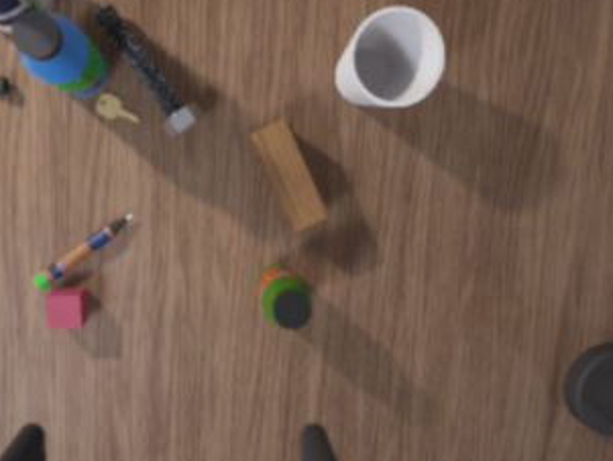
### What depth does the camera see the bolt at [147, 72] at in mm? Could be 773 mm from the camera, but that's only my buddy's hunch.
~431 mm

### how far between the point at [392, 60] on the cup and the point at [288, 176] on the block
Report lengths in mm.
~142 mm

